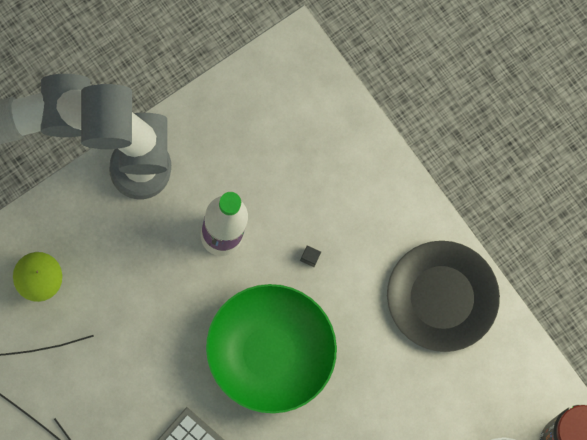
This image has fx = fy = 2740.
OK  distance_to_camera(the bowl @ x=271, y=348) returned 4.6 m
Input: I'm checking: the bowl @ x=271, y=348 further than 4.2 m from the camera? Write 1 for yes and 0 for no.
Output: 1
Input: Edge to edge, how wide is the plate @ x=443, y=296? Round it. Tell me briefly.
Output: The width of the plate @ x=443, y=296 is 0.2 m.
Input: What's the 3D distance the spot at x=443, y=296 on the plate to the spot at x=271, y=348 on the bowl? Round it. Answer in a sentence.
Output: The distance from the spot at x=443, y=296 on the plate to the spot at x=271, y=348 on the bowl is 0.3 m.
